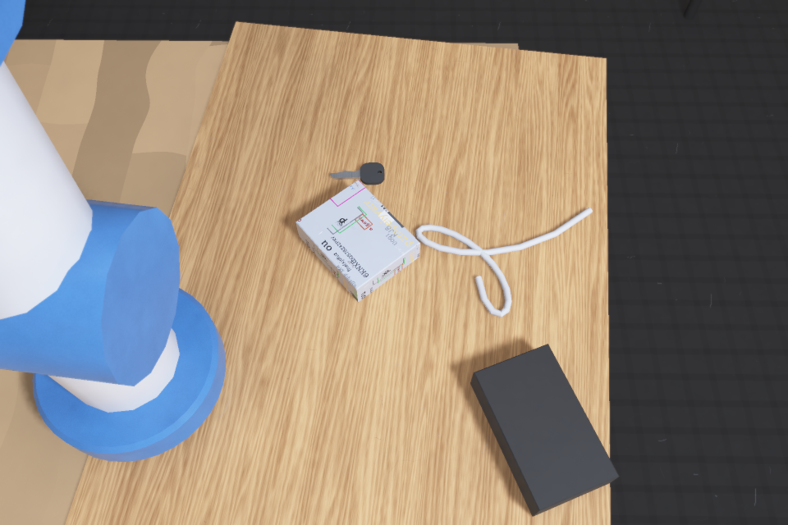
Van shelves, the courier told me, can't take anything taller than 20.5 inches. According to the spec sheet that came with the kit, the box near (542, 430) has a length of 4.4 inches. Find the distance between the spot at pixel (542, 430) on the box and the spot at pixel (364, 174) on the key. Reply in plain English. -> I get 11.3 inches.
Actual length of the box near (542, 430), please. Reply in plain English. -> I'll go with the given 4.4 inches.
